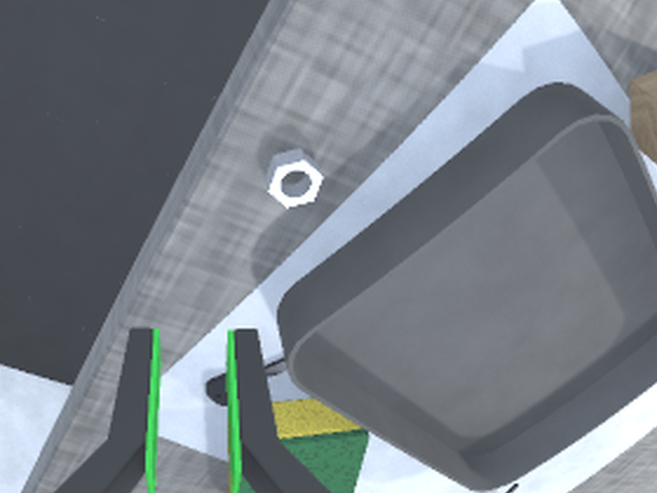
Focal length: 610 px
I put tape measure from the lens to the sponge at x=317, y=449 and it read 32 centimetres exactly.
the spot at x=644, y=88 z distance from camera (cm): 25.3
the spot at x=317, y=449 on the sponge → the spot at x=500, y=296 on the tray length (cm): 12.7
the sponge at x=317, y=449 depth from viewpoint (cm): 32
